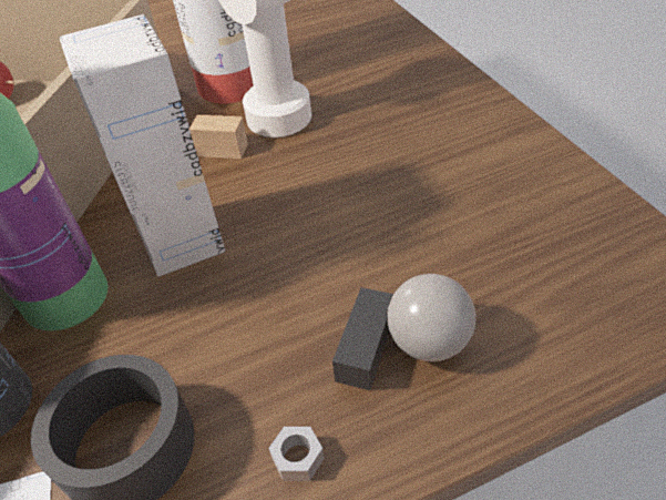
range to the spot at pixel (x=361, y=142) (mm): 681
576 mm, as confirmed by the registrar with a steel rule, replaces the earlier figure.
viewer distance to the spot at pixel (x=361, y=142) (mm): 576
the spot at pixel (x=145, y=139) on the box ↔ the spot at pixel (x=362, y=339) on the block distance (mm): 191
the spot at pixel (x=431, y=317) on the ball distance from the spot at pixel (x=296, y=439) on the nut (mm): 110
